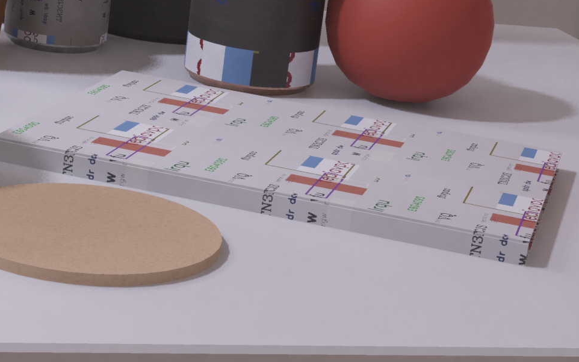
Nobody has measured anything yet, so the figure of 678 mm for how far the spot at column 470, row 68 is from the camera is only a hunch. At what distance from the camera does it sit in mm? Around 761 mm
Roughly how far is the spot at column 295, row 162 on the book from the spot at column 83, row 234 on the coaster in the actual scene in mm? Around 123 mm
